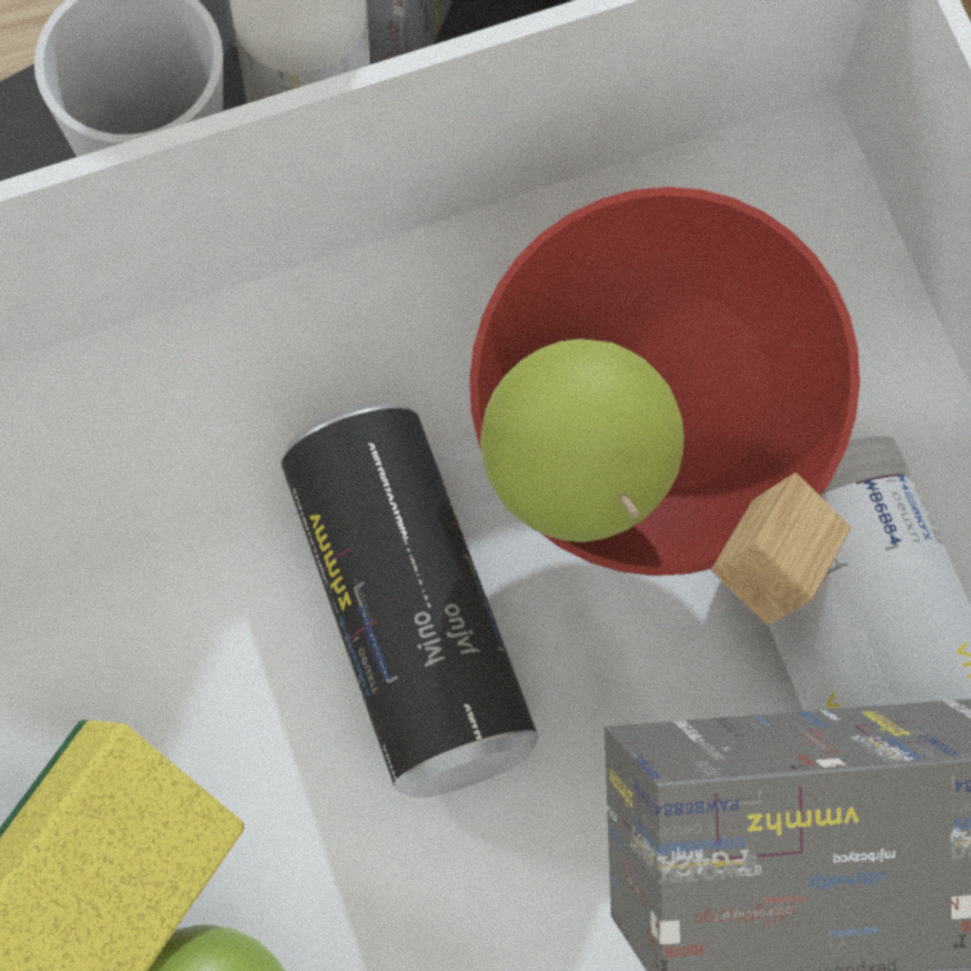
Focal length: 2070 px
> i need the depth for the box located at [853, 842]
I'd estimate 58.8 cm.
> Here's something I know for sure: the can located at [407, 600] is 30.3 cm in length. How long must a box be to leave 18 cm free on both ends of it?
It works out to 66.3 cm.
